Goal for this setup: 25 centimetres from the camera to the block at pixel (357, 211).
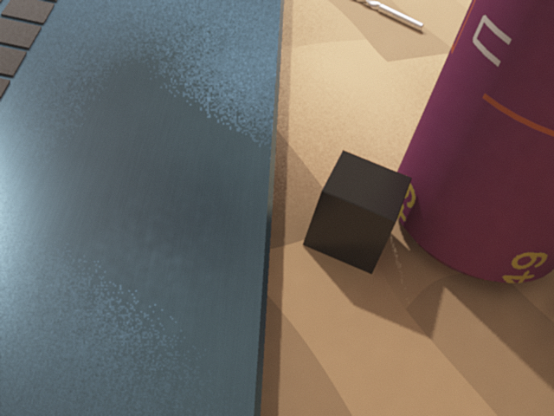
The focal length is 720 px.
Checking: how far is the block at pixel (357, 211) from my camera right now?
21.9 centimetres
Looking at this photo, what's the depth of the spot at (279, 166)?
26.3 centimetres
